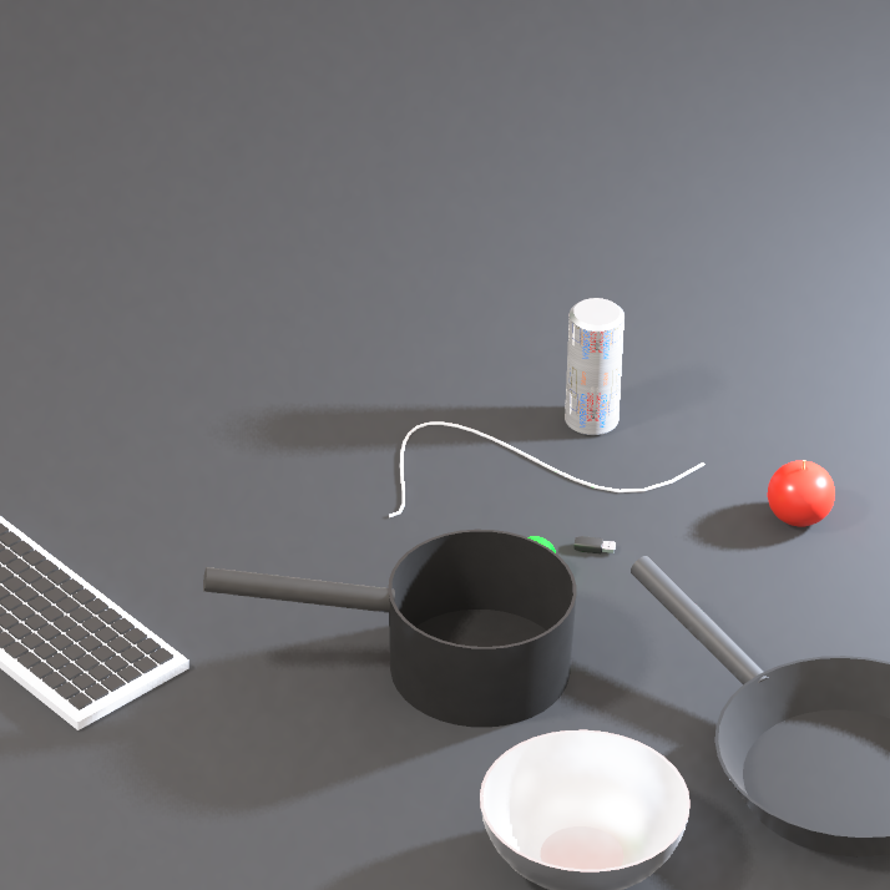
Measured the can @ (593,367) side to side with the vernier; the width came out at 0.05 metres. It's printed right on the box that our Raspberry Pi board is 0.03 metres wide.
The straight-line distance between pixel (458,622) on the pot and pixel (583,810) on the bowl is 0.27 metres.
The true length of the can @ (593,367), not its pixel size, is 0.13 metres.
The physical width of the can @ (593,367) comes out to 0.05 metres.
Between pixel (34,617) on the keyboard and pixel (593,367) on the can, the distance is 0.59 metres.
